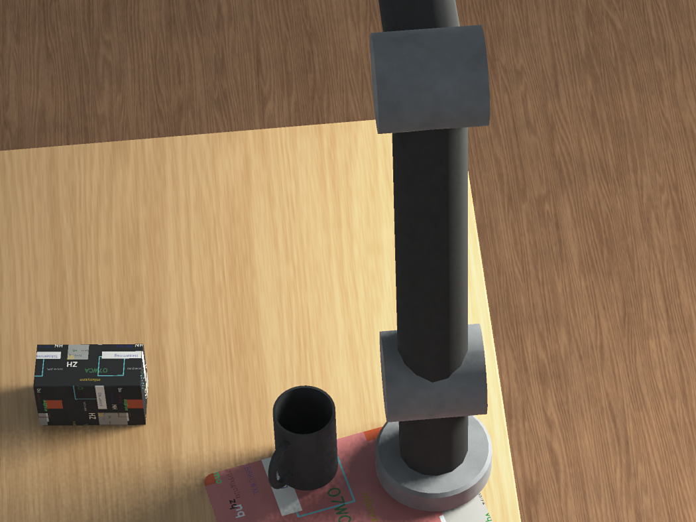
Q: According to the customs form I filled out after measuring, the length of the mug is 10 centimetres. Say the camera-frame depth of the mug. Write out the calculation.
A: True span ≈ 10.0 cm (from the question)
Opposite edges: (301, 489), (307, 385)
Span in the image = √((307 - 301)² + (489 - 385)²) = 104 px
Focal length ≈ 3170 px
Distance = focal length · true span / span in the image = 3170 · 10.0 / 104 = 304.8 cm
